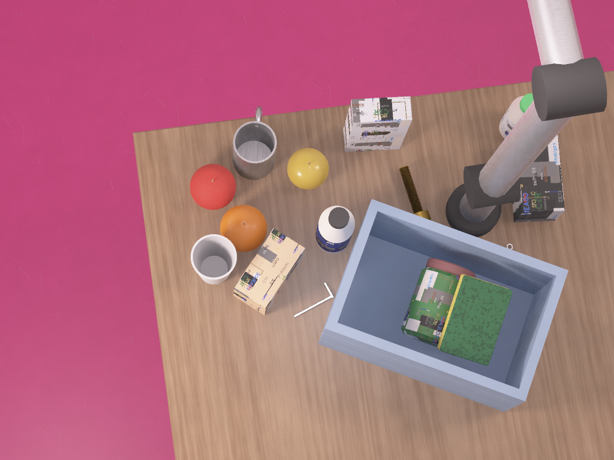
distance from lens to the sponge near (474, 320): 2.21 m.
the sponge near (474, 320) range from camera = 2.21 m
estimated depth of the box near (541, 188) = 2.35 m
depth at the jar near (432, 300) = 2.24 m
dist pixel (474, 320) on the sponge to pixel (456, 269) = 0.08 m
